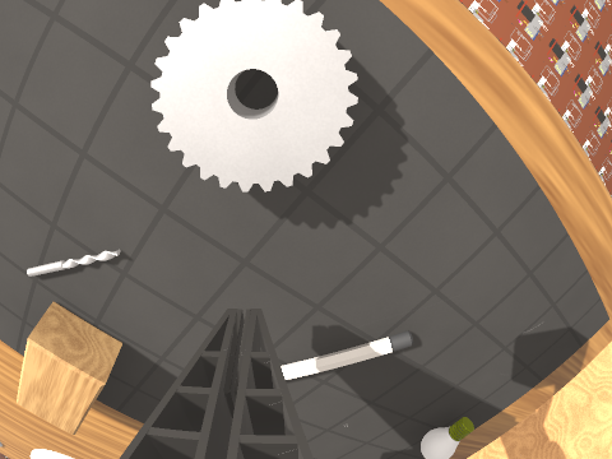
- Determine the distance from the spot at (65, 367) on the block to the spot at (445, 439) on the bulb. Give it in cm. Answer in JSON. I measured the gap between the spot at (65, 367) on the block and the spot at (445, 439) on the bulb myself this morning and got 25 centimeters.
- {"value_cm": 25}
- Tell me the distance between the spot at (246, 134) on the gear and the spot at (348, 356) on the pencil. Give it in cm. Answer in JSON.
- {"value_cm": 12.5}
